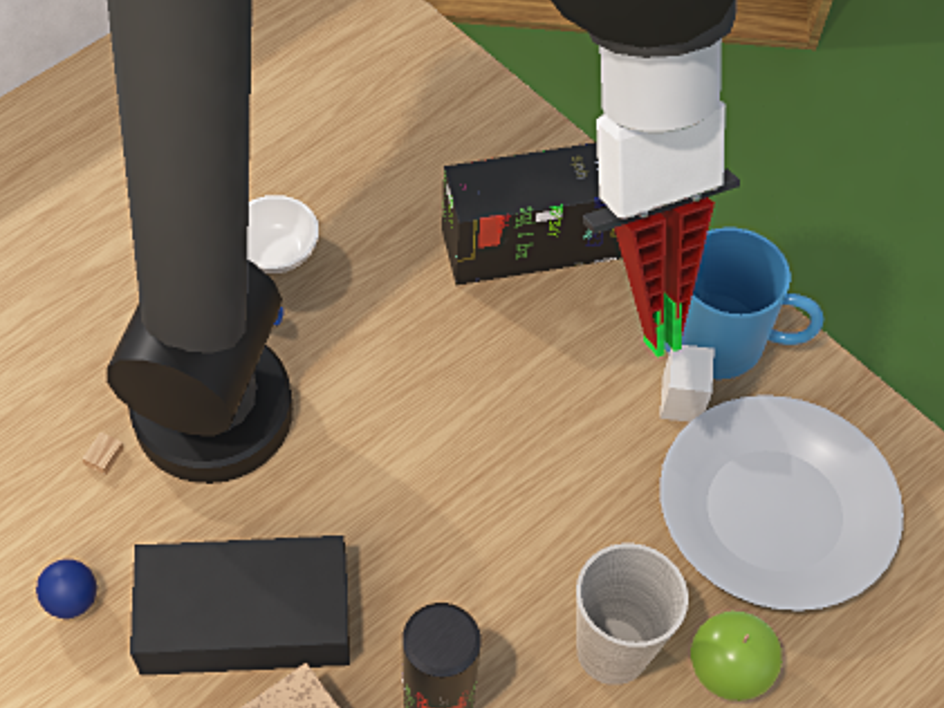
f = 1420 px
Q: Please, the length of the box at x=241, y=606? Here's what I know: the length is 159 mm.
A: 159 mm
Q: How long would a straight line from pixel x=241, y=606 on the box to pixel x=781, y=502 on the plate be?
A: approx. 440 mm
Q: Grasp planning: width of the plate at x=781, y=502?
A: approx. 188 mm
